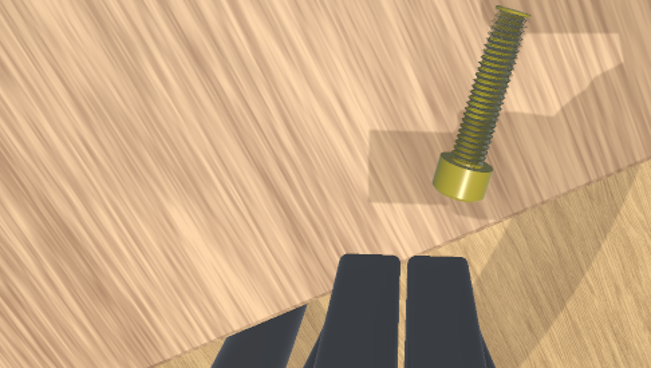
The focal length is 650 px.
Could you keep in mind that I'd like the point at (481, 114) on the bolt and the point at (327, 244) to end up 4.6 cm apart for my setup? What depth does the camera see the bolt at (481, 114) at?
Approximately 16.7 cm.

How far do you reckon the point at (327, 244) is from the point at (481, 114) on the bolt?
Approximately 6.3 cm.

